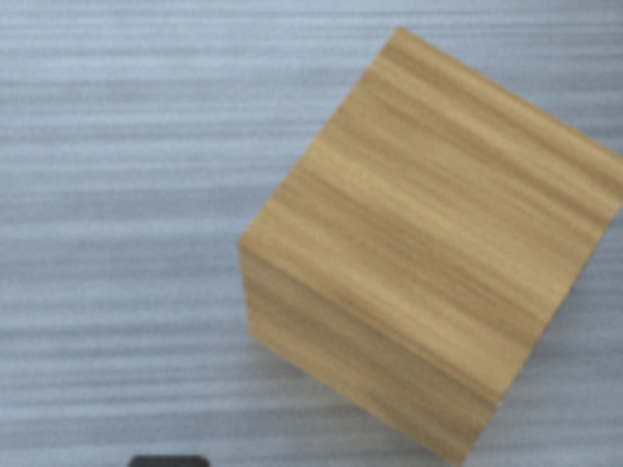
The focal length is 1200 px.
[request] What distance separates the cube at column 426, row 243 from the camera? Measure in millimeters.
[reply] 113 millimeters
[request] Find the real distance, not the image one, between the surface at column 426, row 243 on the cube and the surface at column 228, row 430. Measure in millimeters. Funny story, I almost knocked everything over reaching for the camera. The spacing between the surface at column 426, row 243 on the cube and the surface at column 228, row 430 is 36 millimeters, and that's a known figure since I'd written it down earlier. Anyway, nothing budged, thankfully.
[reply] 36 millimeters
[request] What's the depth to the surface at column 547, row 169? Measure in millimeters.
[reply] 115 millimeters
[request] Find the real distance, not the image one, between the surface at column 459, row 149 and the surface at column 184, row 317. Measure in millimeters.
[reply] 41 millimeters
